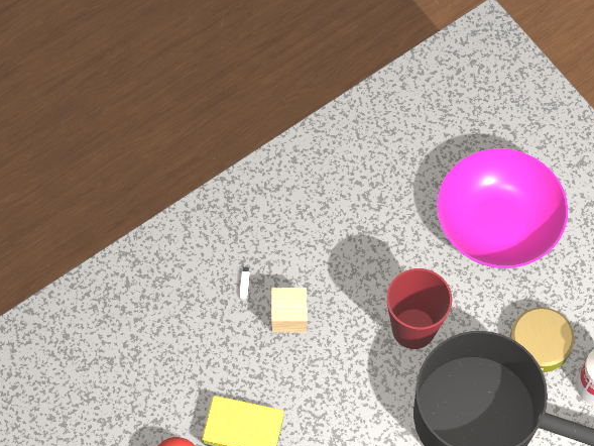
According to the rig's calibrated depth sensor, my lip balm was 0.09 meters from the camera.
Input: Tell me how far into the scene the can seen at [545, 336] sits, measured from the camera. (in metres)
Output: 2.08 meters
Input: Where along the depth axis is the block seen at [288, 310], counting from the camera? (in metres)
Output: 2.08 meters
